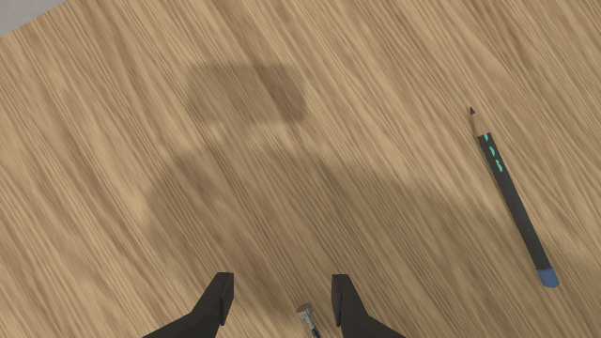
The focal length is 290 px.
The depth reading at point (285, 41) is 18cm.
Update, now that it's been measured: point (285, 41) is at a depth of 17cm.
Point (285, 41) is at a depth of 17cm.
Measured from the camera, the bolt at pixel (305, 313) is 15cm away.
